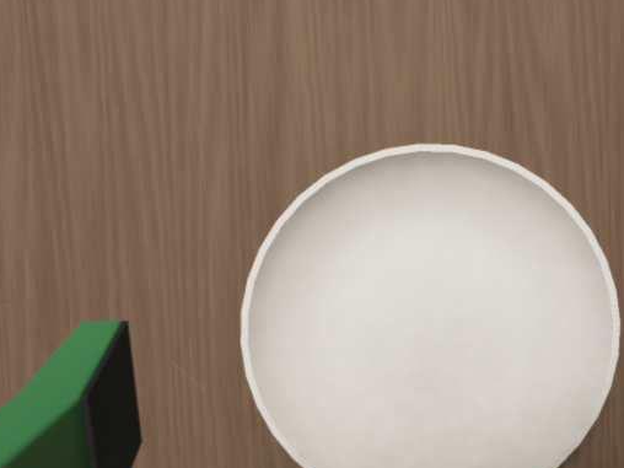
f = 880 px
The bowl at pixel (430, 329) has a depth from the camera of 41 cm.
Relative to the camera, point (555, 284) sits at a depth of 40 cm.
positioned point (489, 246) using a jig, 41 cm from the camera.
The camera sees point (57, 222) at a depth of 43 cm.
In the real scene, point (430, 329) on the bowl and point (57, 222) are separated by 19 cm, point to point.
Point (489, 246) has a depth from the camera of 41 cm.
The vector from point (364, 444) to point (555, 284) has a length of 12 cm.
